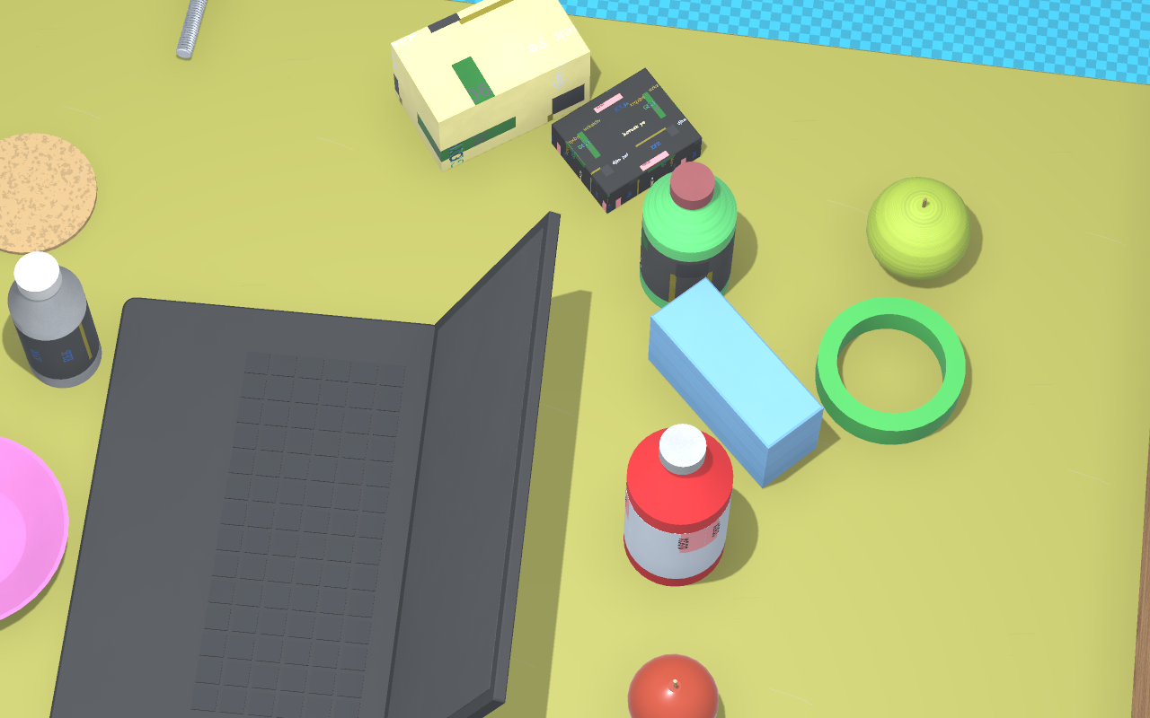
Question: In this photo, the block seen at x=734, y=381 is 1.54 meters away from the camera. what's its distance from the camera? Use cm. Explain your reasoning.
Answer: Distance = 154.0 cm (as stated)
So the depth is 154.0 cm.
